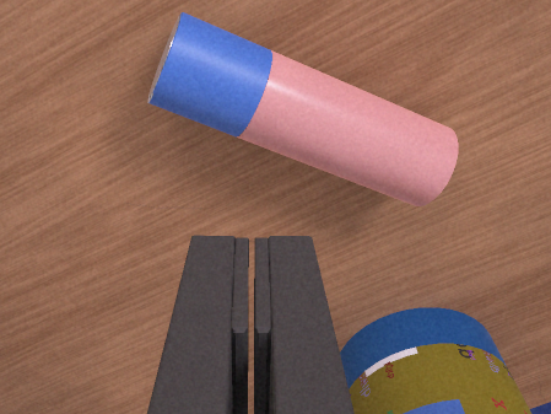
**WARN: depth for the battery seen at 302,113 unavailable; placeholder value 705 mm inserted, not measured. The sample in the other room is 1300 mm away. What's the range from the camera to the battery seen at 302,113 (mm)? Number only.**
125

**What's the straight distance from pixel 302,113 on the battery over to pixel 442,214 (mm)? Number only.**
64

